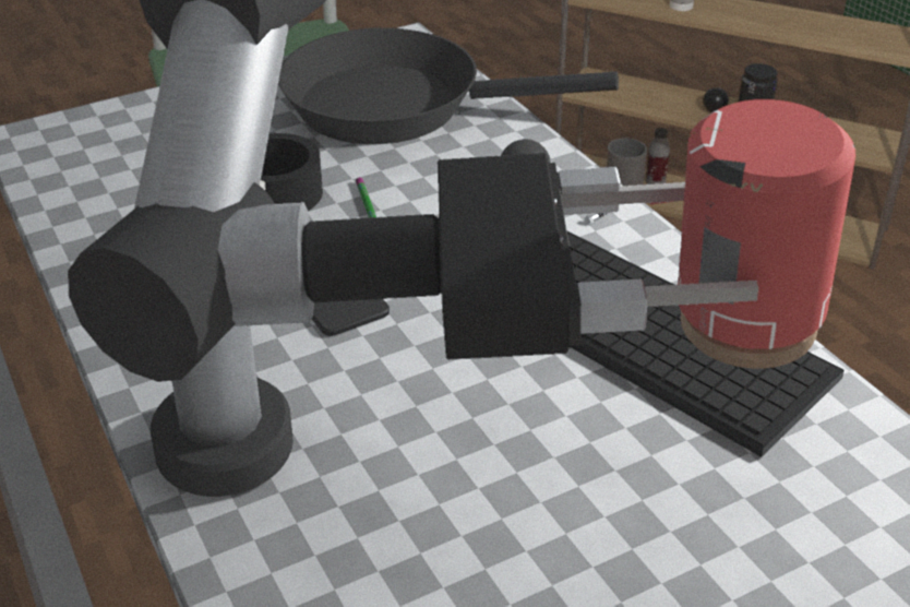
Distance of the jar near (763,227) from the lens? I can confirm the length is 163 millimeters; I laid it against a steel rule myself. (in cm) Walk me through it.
Physical size = 16.3 cm (as stated)
Edge pixels: (735, 364), (779, 100)
Size in pixels = √((779 − 735)² + (364 − 100)²) = 268 px
Focal length ≈ 1200 px
Depth = focal length × physical size ÷ size in pixels = 1200 × 16.3 ÷ 268 = 73.0 cm
